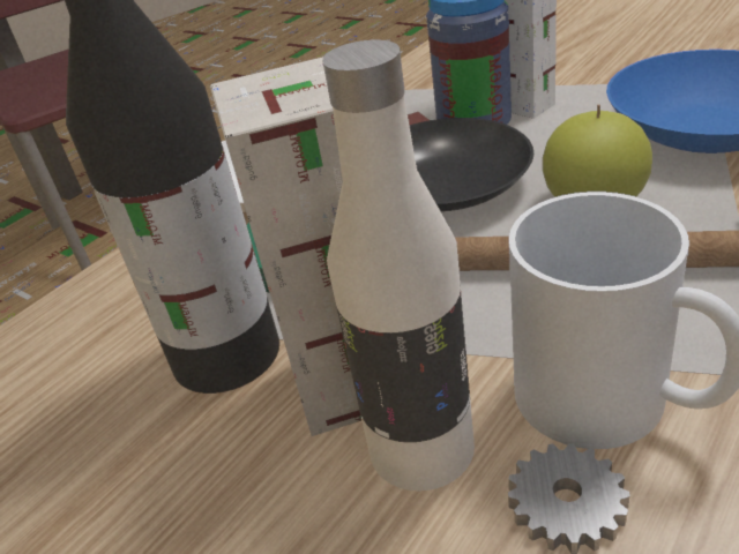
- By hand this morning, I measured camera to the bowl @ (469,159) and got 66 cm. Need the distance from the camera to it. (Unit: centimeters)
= 66
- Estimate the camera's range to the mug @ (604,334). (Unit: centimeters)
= 34.5
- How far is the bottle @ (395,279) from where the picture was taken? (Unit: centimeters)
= 30.7
